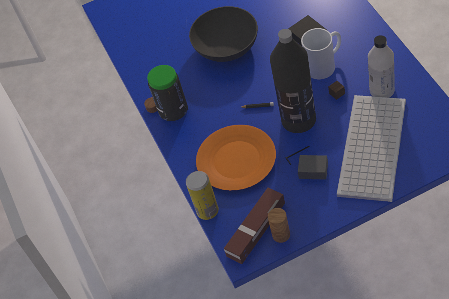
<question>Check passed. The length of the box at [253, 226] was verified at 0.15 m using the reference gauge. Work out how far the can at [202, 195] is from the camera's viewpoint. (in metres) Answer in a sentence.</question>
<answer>The camera is separated from the can at [202, 195] by 1.55 m.</answer>
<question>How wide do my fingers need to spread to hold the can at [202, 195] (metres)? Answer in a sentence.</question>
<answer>The width across the can at [202, 195] works out to 0.04 m.</answer>
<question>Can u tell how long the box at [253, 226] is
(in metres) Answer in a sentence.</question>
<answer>The overall length of the box at [253, 226] works out to 0.15 m.</answer>
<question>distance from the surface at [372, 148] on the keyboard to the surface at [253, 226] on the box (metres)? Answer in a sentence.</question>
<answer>The distance from the surface at [372, 148] on the keyboard to the surface at [253, 226] on the box is 0.28 m.</answer>
